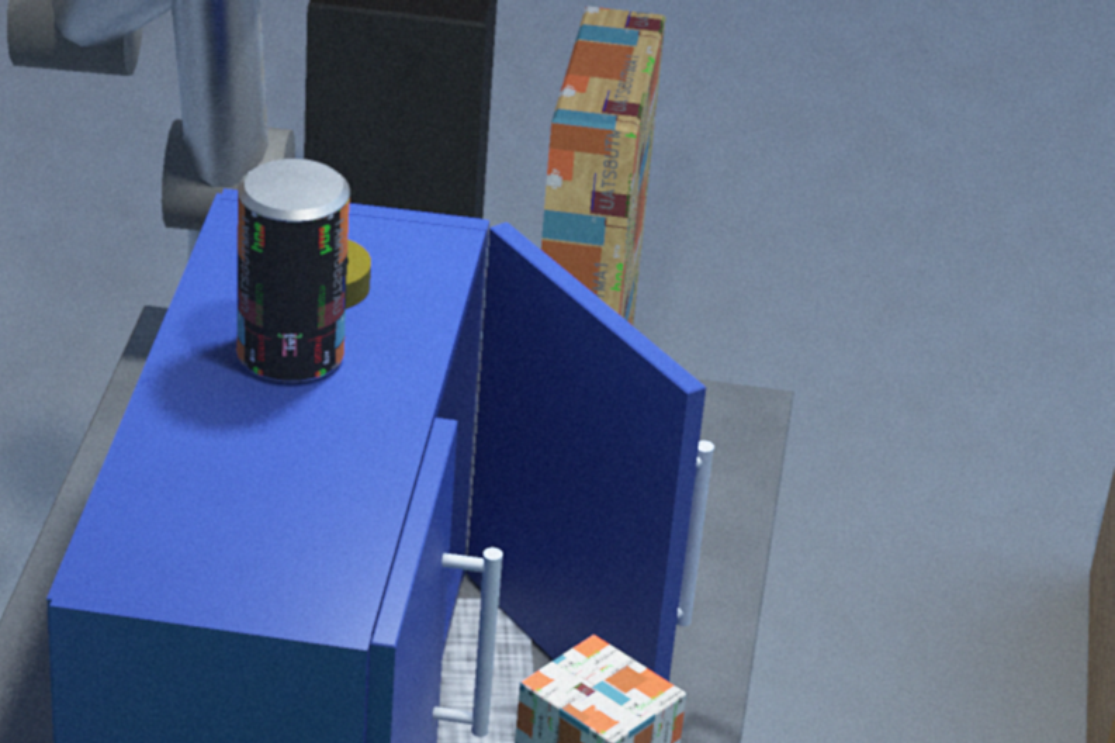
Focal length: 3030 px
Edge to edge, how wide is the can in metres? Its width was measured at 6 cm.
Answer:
In reality, the can is 0.06 meters wide.
